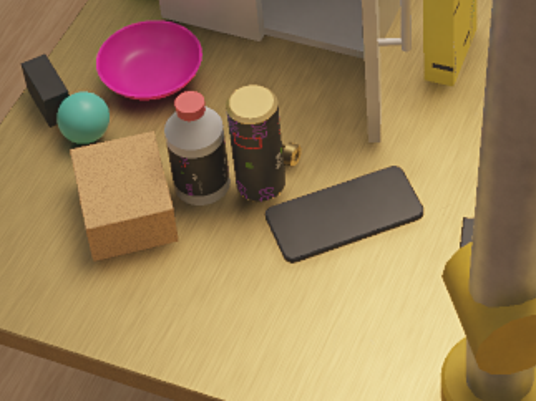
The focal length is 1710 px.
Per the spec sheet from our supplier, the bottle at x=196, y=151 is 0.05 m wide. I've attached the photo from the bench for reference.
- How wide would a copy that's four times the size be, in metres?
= 0.2
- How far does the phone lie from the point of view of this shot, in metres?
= 1.5
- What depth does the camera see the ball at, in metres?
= 1.54
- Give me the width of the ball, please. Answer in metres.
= 0.05
